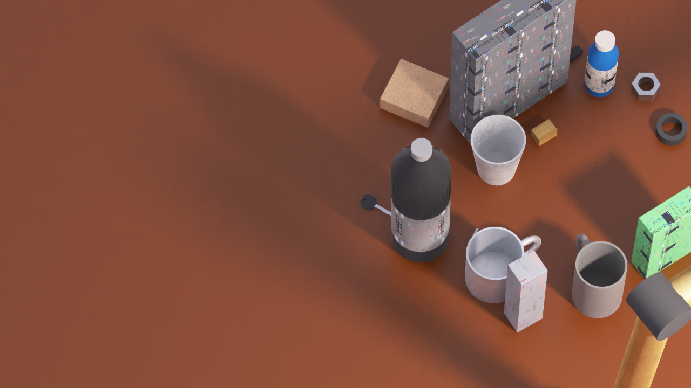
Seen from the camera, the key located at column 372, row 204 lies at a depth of 4.64 m.
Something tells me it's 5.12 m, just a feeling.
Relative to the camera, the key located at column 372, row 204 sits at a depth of 4.64 m.
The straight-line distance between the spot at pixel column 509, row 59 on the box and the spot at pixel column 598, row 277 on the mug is 0.36 m.
